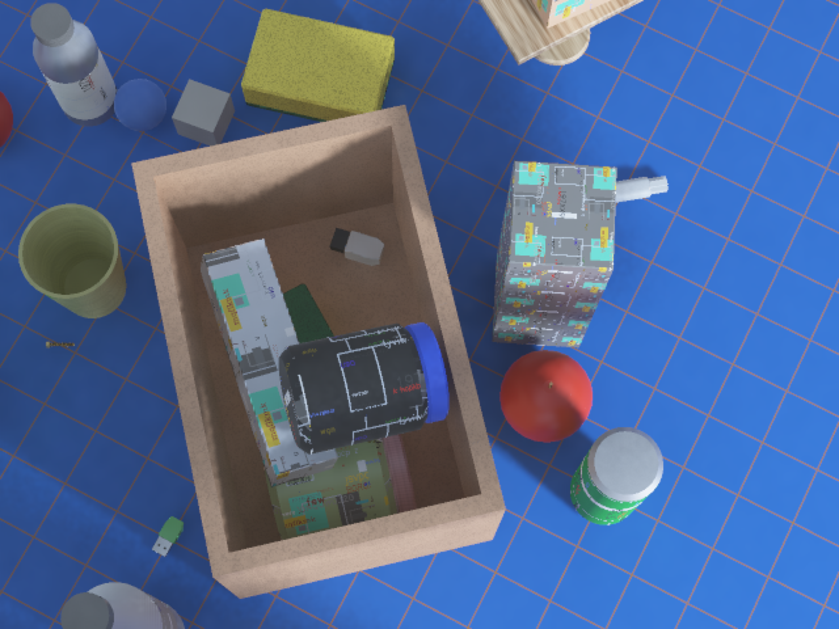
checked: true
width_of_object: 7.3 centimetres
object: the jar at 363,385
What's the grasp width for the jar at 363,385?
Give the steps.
Real size = 7.3 cm (from the question)
No estimate is needed, so the answer is 7.3 cm.
